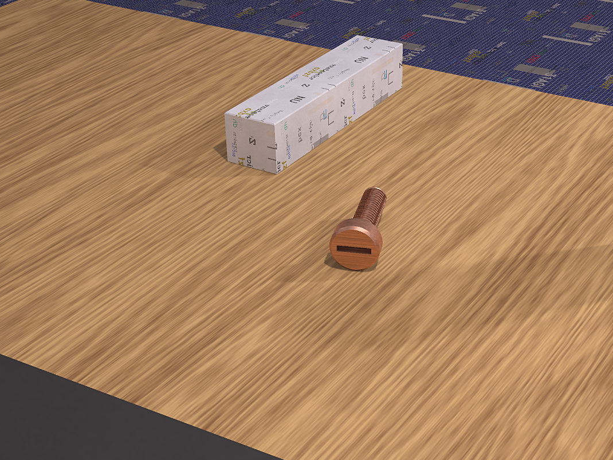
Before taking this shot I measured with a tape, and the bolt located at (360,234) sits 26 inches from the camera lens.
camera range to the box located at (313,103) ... 32 inches
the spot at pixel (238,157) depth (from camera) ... 32 inches
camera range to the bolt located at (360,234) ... 26 inches
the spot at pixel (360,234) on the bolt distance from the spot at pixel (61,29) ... 21 inches
